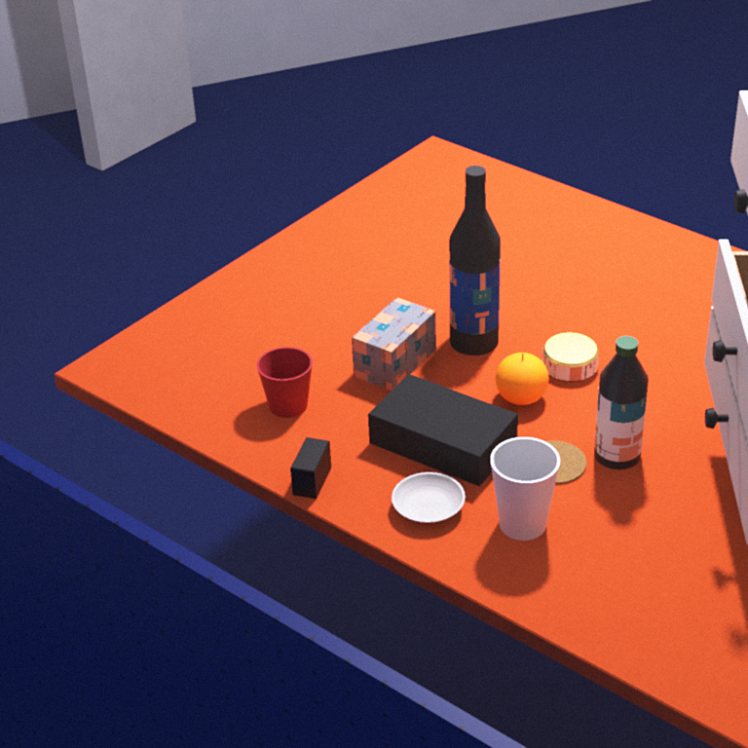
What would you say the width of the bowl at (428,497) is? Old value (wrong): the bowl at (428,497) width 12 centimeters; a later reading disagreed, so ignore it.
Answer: approximately 10 centimeters
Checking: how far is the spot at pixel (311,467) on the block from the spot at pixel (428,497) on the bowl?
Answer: approximately 16 centimeters
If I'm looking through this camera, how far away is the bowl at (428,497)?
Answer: approximately 197 centimeters
